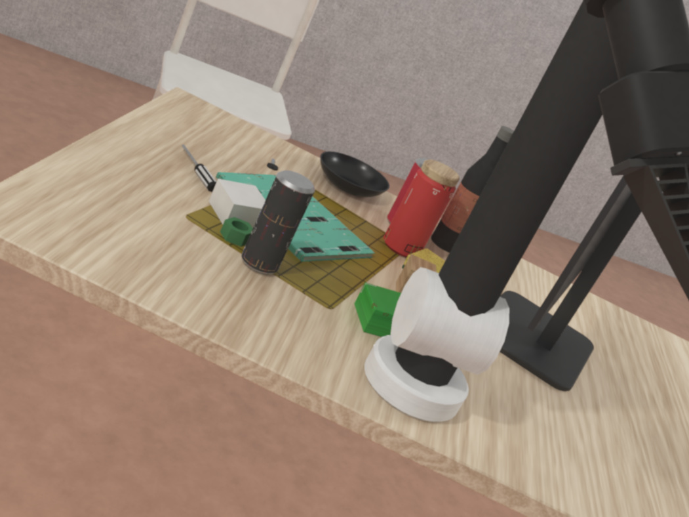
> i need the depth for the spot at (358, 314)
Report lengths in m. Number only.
1.151
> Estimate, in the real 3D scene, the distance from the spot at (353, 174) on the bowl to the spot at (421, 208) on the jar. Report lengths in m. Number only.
0.278
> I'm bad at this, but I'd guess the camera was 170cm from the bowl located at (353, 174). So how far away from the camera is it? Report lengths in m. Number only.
1.588
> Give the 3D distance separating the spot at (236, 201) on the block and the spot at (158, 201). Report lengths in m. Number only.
0.107
